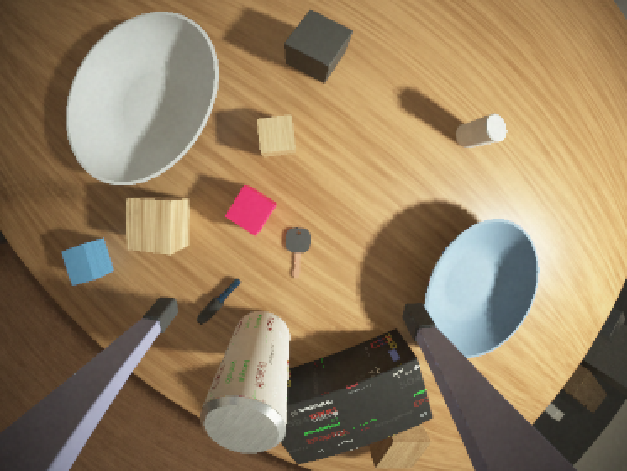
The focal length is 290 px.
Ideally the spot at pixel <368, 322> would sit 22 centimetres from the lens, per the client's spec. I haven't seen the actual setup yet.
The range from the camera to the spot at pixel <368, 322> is 28 centimetres.
